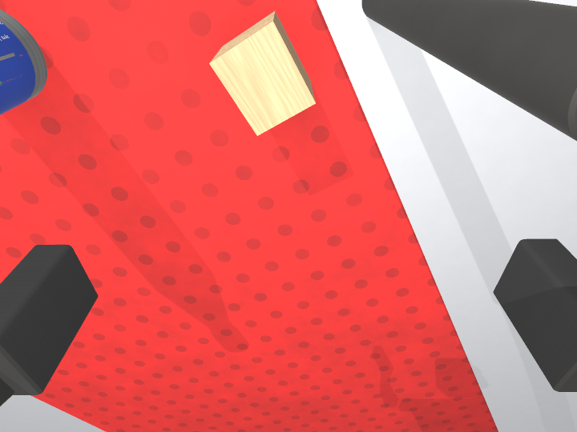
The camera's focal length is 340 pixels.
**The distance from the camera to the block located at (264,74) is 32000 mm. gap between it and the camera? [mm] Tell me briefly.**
About 201 mm, going by the photo. Is 32000 mm a typo?

